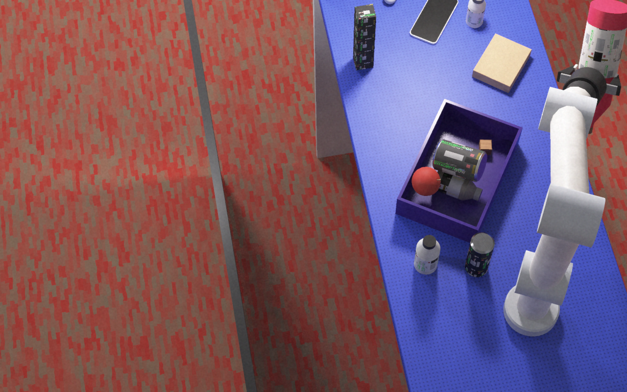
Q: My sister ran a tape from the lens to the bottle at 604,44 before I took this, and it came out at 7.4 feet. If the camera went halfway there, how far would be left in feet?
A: 3.7
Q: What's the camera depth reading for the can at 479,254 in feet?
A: 7.3
